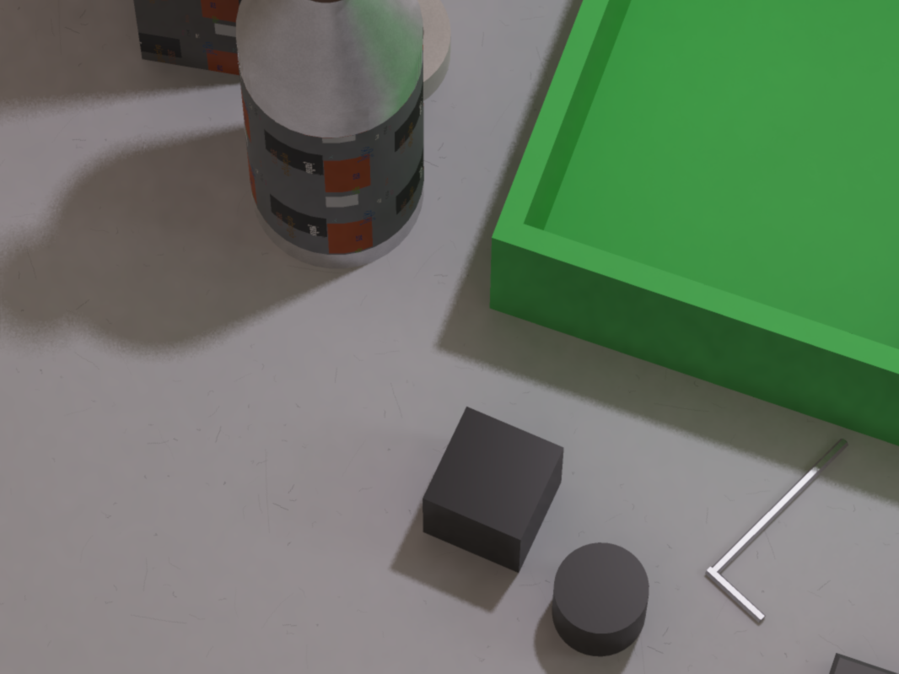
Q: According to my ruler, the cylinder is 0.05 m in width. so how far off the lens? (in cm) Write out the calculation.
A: Actual size = 5.0 cm (your figure)
Edges: (553, 593), (647, 605)
Size in the image = sqrt((647 - 553)^2 + (605 - 593)^2) = 95 px
Focal length ≈ 4580 px
Distance = focal length * actual size / size in the image = 4580 * 5.0 / 95 = 241.1 cm
